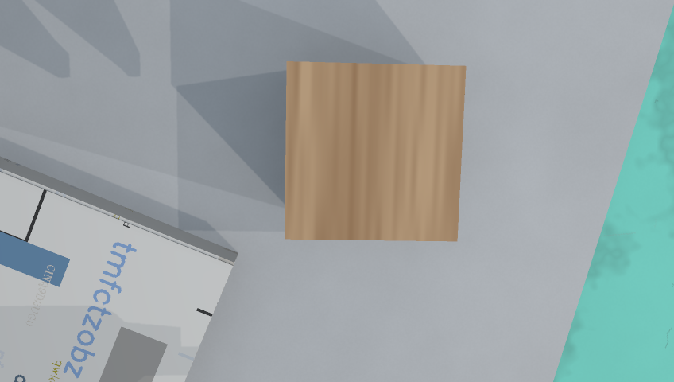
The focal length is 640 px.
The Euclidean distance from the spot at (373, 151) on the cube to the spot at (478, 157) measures 0.07 metres.
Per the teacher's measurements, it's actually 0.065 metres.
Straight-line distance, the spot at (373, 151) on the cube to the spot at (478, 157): 0.065 metres.
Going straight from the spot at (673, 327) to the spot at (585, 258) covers 0.045 metres.
